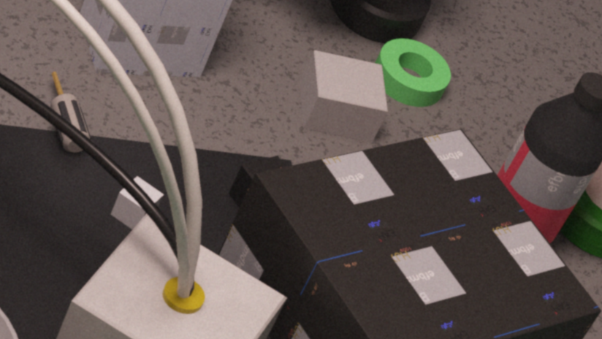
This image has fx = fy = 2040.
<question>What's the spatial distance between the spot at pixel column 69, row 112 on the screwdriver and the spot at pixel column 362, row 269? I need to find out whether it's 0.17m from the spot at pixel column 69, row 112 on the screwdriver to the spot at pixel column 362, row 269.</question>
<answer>0.28m</answer>
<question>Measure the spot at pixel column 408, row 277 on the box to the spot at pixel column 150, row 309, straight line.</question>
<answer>0.19m</answer>
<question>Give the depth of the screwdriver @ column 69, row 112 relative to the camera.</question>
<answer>1.58m</answer>
